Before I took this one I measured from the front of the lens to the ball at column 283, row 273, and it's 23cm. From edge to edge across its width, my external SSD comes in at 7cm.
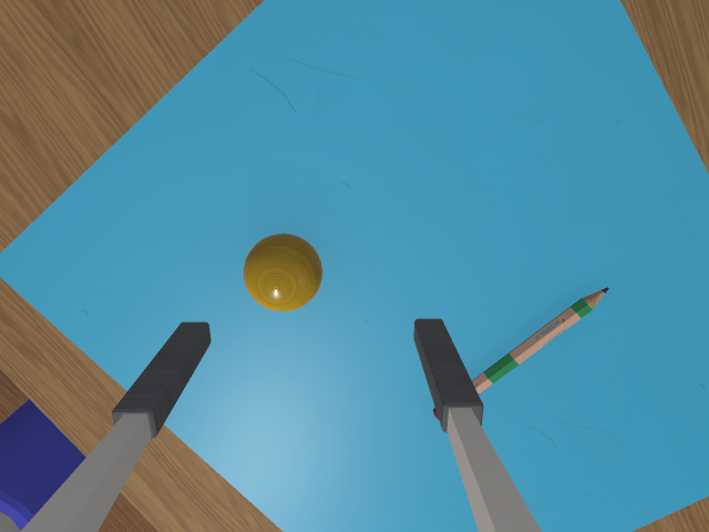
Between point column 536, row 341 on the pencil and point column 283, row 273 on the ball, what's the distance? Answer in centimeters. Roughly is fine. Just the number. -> 17
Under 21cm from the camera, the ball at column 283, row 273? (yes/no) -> no
